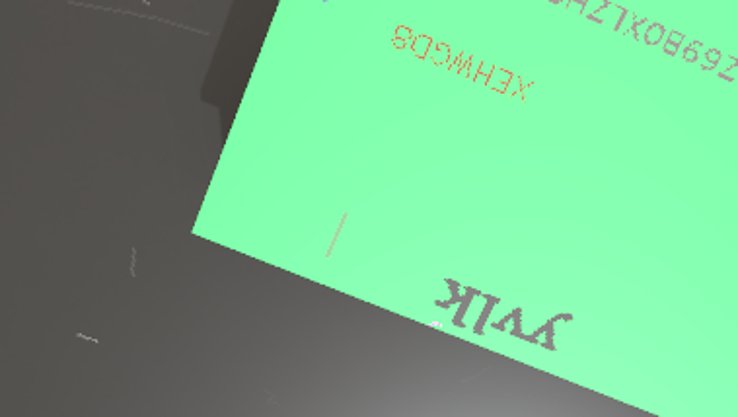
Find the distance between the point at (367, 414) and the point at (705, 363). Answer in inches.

I get 2 inches.

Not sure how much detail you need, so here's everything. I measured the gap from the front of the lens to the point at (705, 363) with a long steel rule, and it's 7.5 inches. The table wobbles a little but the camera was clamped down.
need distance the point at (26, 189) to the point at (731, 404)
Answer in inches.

3.8 inches

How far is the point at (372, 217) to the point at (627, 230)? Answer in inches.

1.3 inches

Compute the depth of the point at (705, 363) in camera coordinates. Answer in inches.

It's 7.5 inches away.

